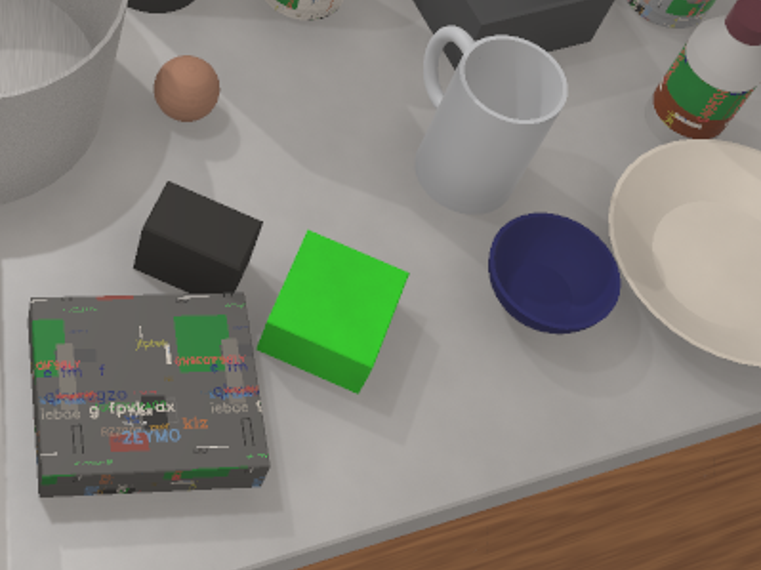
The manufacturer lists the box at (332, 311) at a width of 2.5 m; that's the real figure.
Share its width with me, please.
About 2.5in, going by the photo. Is 2.5 m a typo?

